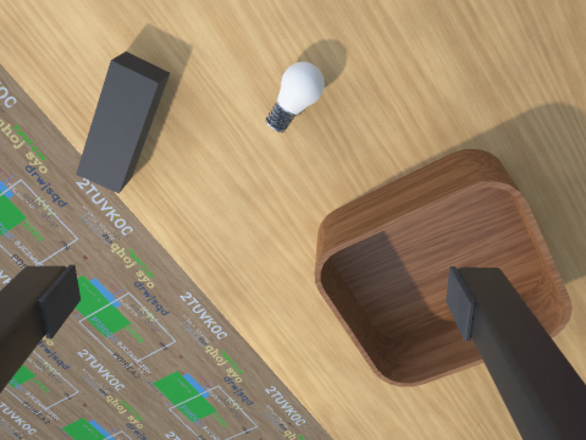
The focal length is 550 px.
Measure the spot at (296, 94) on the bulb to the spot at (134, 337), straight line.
145.4 cm
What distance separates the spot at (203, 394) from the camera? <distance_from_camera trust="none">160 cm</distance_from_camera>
165.9 cm
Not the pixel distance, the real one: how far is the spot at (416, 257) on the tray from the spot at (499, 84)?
10.1 cm
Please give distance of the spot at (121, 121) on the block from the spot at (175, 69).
3.7 cm
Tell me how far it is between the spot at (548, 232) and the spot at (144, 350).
146.5 cm
